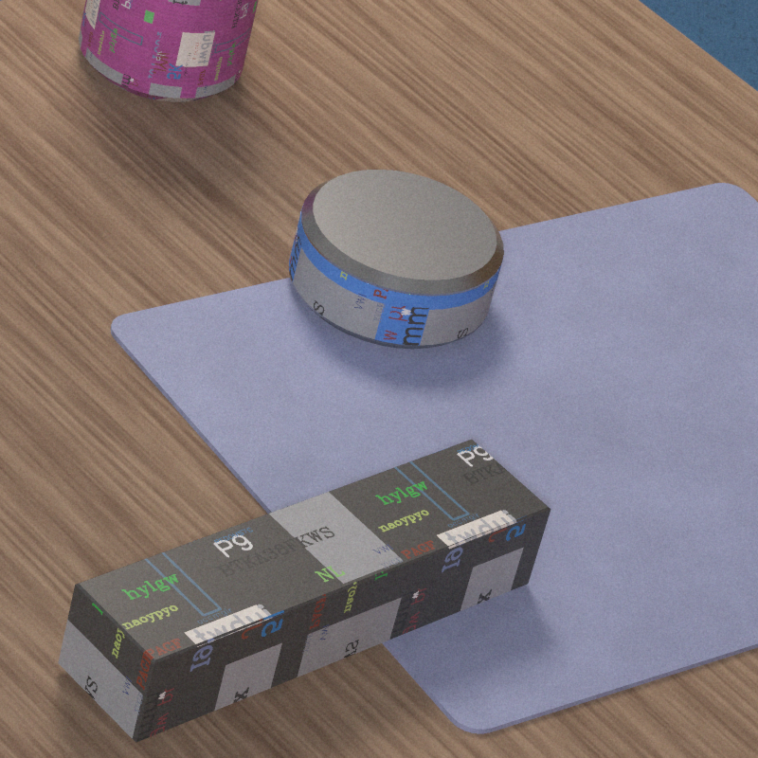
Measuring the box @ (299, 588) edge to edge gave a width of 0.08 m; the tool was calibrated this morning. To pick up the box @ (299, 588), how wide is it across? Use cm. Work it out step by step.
Physical span = 8.0 cm (your figure)
So the width is 8.0 cm.
